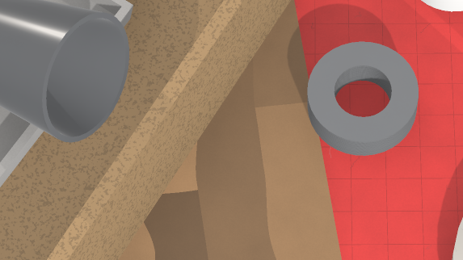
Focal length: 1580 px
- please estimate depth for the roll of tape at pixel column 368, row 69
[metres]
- The camera depth at the roll of tape at pixel column 368, row 69 is 0.89 m.
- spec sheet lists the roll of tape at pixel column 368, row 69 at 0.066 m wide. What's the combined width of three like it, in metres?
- That would be 0.198 m.
